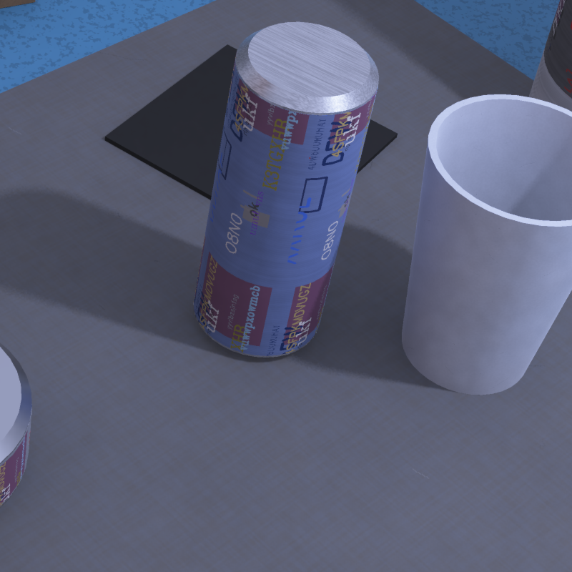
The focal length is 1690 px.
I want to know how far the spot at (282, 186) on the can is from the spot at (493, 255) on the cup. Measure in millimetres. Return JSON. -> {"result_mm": 83}
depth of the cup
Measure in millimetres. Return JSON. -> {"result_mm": 625}
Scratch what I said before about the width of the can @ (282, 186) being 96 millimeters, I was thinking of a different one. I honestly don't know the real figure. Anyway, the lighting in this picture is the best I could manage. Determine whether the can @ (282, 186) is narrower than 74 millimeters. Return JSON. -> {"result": true}
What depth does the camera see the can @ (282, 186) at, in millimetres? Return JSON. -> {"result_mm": 619}
